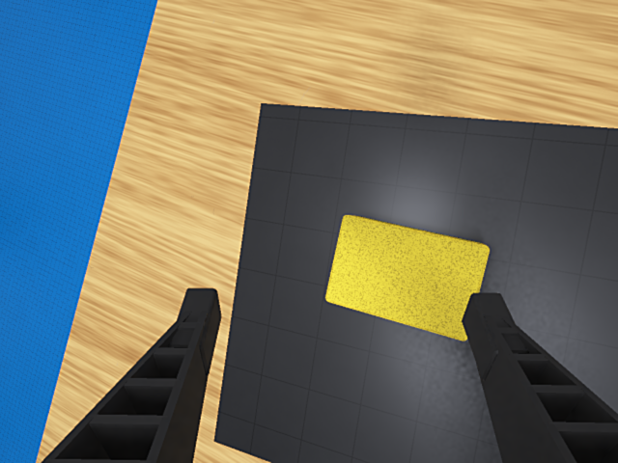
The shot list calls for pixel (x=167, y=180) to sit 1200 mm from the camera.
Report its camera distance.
410 mm.
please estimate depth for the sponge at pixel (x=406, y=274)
297 mm.
